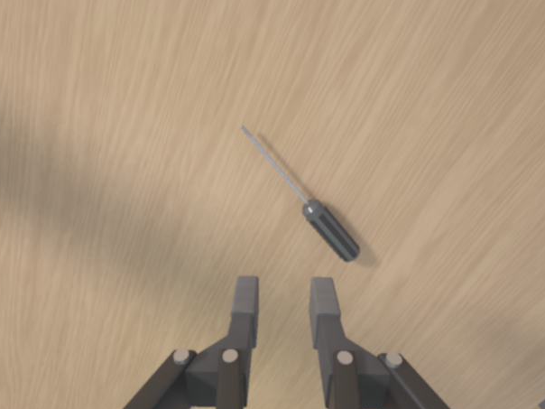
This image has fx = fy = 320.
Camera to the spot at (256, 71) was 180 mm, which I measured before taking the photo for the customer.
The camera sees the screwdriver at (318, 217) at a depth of 204 mm.
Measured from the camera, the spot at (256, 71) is 180 mm away.
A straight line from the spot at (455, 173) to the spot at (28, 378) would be 391 mm long.
